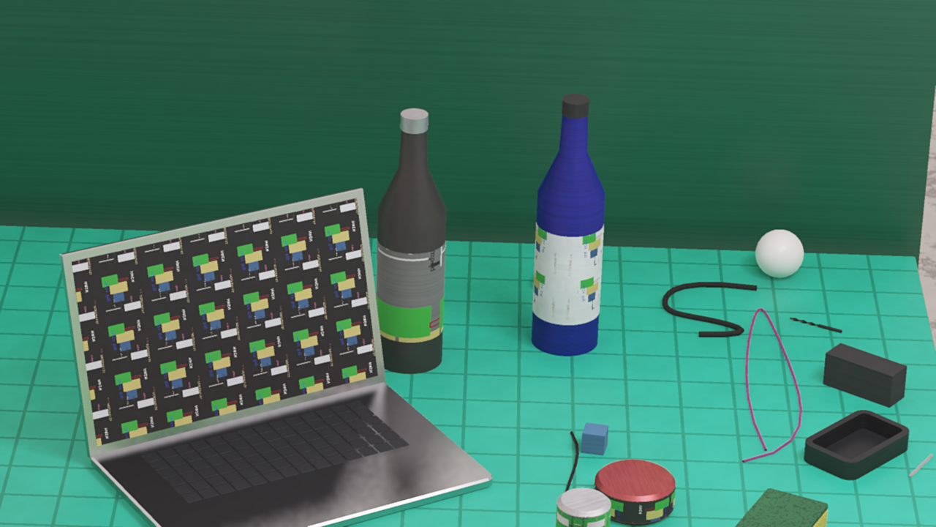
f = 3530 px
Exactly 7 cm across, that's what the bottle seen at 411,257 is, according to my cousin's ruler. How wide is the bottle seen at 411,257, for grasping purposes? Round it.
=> The answer is 7 cm.
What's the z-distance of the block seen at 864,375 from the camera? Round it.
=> The camera is 369 cm from the block seen at 864,375.
